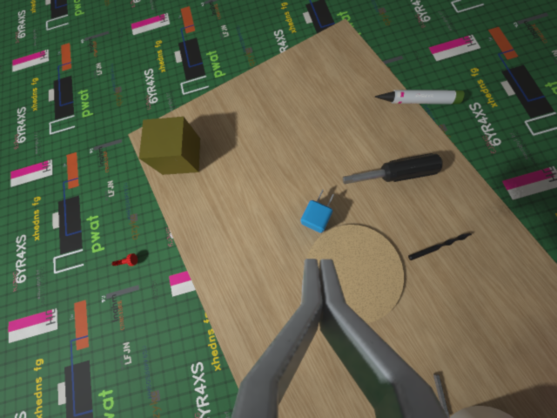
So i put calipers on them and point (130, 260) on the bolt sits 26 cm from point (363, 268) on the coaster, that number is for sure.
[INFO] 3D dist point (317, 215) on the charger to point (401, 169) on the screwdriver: 11 cm.
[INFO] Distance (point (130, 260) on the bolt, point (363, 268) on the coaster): 26 cm.
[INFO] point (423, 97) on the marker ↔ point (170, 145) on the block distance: 30 cm.
